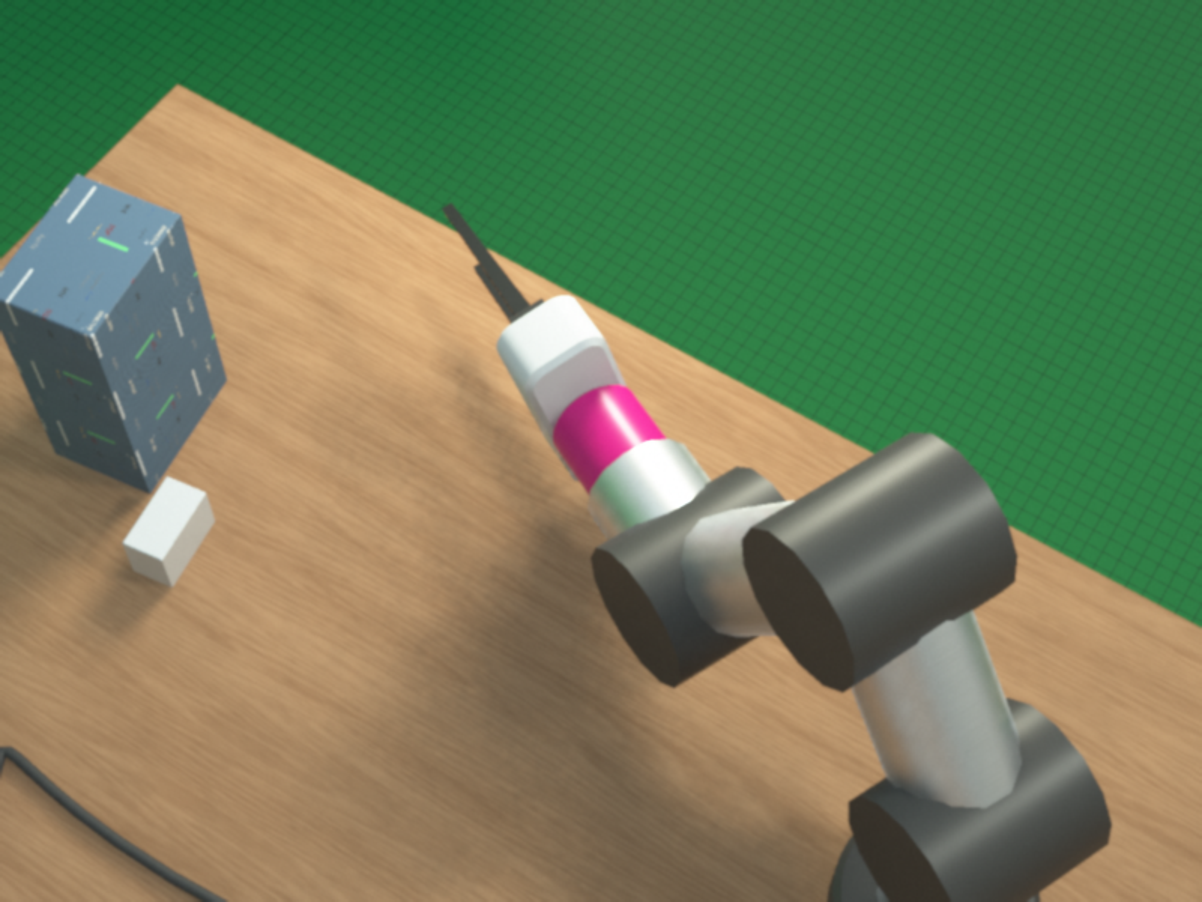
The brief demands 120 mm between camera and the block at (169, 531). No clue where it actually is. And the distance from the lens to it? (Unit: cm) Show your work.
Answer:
Actual size ≈ 5.8 cm
Endpoints: (142, 573), (196, 488)
Size in the image = √((196 - 142)² + (573 - 488)²) = 101 px
Focal length ≈ 1890 px
Depth = focal length × actual size / size in the image = 1890 × 5.8 / 101 = 108.5 cm
